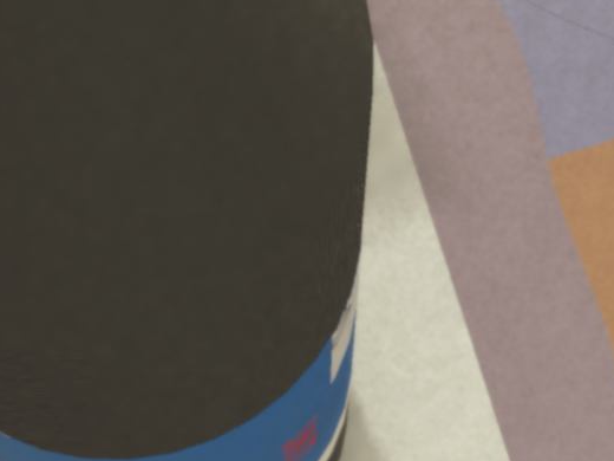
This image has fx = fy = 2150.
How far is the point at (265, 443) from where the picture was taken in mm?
roughly 405 mm
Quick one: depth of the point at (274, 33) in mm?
roughly 289 mm
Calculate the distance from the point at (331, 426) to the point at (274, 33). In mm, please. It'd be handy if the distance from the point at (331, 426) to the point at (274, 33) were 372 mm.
roughly 186 mm
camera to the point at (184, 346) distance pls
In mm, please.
roughly 311 mm
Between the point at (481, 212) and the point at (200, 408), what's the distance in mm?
roughly 213 mm
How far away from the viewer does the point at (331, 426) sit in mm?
roughly 462 mm
